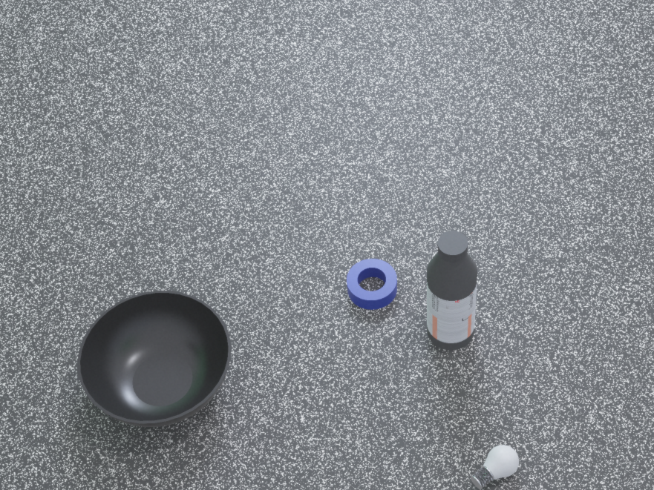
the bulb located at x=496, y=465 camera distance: 4.3 ft
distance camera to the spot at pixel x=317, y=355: 4.7 ft
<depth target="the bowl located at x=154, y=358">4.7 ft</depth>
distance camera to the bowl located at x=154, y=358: 4.7 ft
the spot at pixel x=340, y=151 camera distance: 5.2 ft
